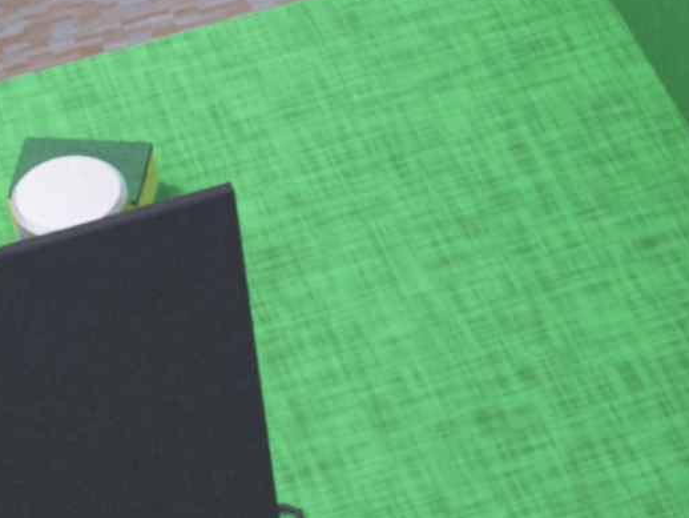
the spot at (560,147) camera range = 2.07 meters
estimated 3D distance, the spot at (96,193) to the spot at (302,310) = 0.16 meters
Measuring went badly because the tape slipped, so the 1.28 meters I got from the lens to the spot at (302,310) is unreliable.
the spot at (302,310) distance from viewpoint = 1.98 meters
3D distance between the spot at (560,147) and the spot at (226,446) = 0.63 meters
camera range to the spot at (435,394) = 1.92 meters
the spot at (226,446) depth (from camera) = 1.5 meters
